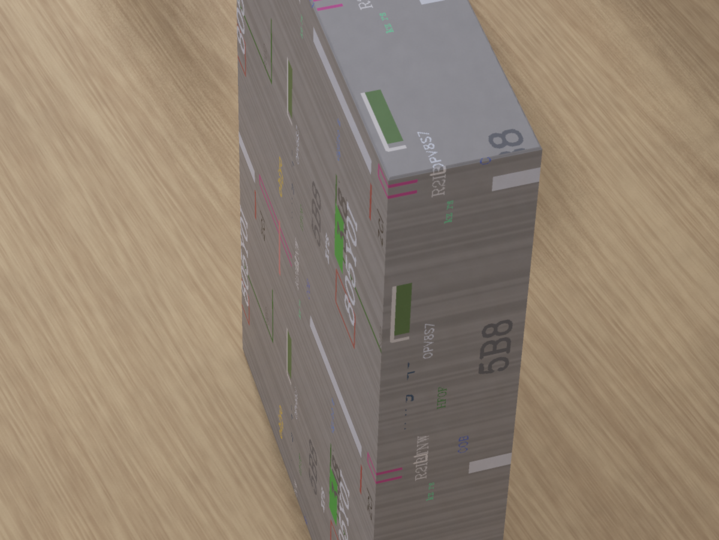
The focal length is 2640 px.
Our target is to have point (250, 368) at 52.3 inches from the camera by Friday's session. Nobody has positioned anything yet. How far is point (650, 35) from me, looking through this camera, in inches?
I'd estimate 54.3 inches.
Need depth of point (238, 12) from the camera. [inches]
I'd say 42.1 inches.
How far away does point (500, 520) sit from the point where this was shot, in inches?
That's 40.8 inches.
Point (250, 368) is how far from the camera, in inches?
It's 47.8 inches away.
